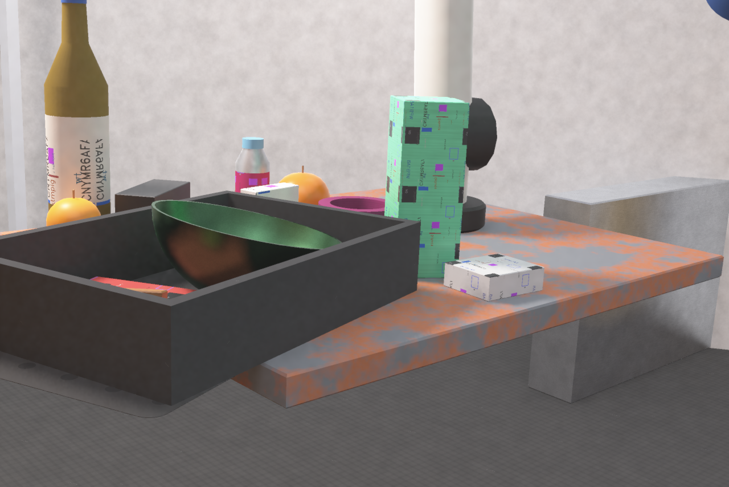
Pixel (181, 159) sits 349.5 cm from the camera.
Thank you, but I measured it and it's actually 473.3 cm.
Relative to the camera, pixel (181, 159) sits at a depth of 473.3 cm.
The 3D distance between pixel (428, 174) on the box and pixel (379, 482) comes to 183.9 cm.
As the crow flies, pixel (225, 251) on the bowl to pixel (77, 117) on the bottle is 54.8 cm.
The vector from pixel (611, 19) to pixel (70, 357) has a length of 371 cm.
